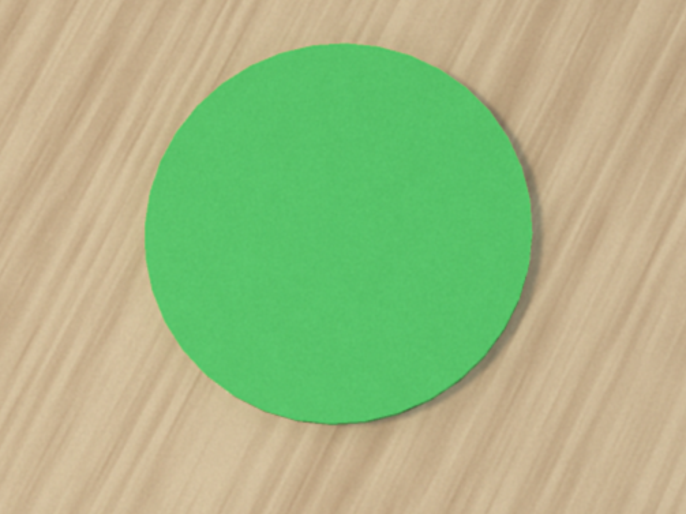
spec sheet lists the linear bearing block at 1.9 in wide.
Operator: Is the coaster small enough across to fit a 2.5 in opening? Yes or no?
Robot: No.
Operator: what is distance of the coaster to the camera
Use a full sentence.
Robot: The camera sees the coaster at a depth of 17.6 in.
